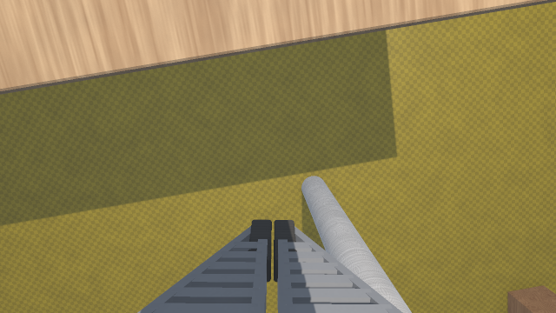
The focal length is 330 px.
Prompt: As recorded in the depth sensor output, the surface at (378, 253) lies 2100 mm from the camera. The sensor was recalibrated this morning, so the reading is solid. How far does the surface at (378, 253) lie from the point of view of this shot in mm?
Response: 2100 mm

